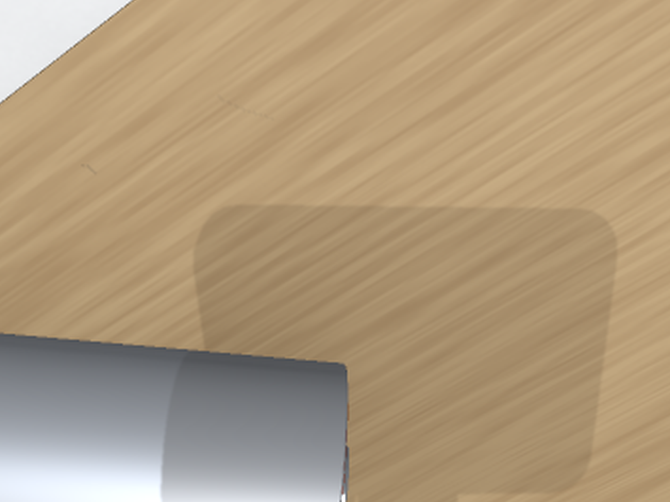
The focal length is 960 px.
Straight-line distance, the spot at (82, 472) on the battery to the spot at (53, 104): 4.2 centimeters.
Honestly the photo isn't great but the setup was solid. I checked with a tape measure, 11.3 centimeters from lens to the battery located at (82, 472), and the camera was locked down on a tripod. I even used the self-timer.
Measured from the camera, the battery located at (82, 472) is 11.3 centimeters away.
